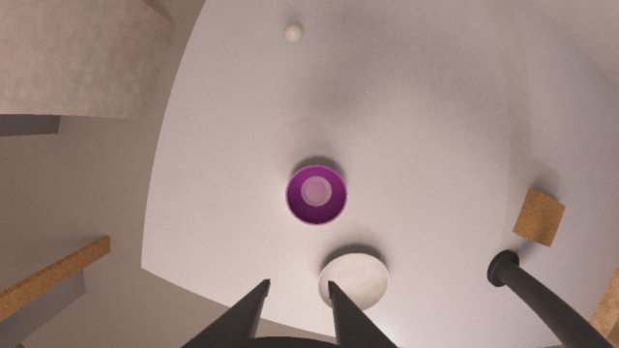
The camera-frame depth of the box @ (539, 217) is 16.3 inches.
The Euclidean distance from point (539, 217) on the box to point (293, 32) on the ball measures 24.3 inches.
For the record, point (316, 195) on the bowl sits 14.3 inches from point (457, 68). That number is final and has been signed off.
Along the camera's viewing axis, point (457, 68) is 16.6 inches out.
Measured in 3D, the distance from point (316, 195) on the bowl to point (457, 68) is 14.3 inches.
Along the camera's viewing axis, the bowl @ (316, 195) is 18 inches out.
